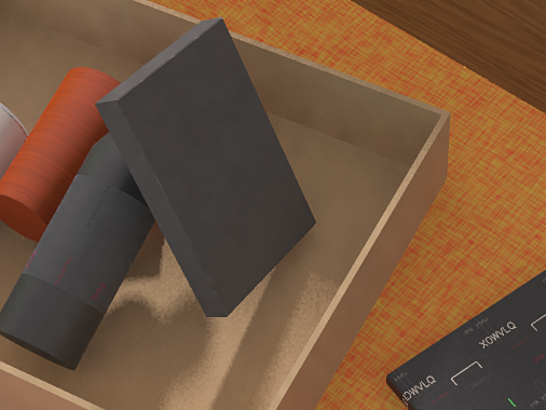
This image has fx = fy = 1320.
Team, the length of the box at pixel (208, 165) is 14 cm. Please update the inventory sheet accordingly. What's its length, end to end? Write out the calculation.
True span = 14.0 cm (as stated)
No estimate is needed, so the answer is 14.0 cm.
